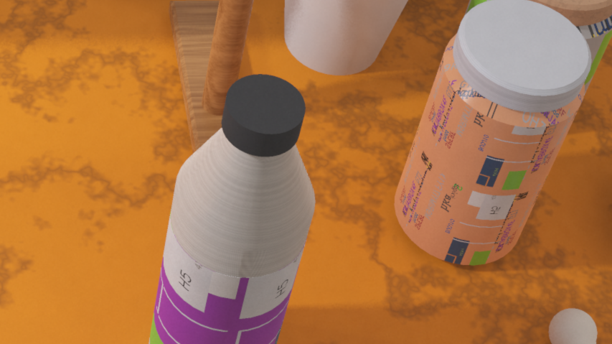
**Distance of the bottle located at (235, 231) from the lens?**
It's about 54.9 centimetres away.

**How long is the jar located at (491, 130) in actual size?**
Around 13.8 centimetres long.

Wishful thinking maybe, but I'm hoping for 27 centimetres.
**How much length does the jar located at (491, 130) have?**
I'd say 13.8 centimetres.

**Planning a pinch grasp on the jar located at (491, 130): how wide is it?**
6.5 centimetres wide.

